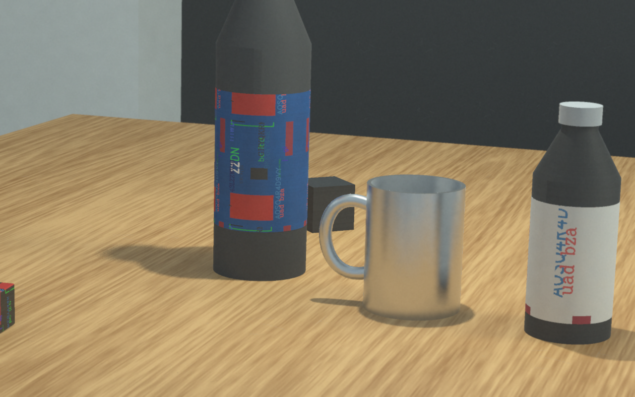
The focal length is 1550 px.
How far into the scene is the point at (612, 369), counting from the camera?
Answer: The depth is 103.6 centimetres.
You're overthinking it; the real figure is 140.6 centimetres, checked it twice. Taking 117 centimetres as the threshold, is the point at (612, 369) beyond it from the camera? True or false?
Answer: True.
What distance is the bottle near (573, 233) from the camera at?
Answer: It's 145.8 centimetres away.
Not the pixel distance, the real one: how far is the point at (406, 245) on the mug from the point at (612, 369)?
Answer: 24.4 centimetres
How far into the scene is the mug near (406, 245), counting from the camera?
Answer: It's 153.1 centimetres away.
